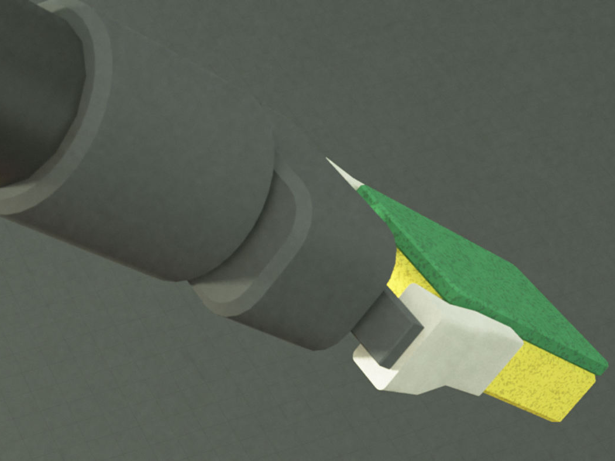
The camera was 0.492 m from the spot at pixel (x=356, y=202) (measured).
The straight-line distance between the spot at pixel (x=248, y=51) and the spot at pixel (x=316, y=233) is 0.881 m.
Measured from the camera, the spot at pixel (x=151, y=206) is 0.438 m away.
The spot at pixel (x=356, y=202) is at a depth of 0.492 m.
